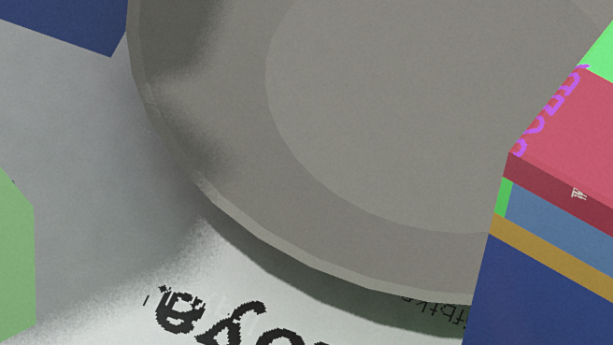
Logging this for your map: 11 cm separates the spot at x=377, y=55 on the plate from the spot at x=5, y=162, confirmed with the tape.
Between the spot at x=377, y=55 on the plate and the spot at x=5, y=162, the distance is 11 cm.
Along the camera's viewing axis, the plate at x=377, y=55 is 80 cm out.
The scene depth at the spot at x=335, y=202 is 77 cm.
